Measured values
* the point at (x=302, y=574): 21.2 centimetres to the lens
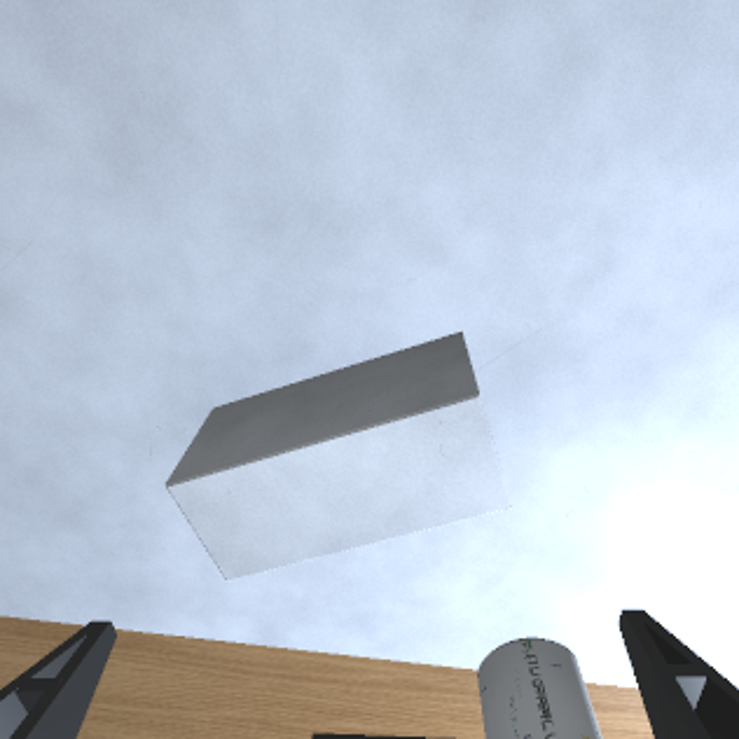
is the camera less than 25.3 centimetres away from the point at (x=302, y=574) yes
